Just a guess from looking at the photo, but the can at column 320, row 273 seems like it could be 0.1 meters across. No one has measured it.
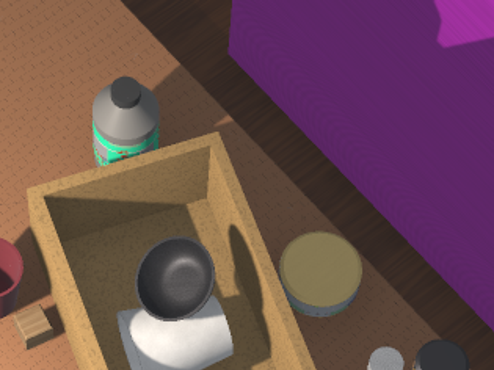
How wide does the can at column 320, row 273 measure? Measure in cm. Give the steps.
Distance ≈ 217.7 cm
Endpoints: (278, 274), (361, 274)
Size in the image = 361 - 278 = 83 px
Focal length ≈ 2130 px
True size = distance · size in the image / focal length = 217.7 · 83 / 2130 = 8.5 cm
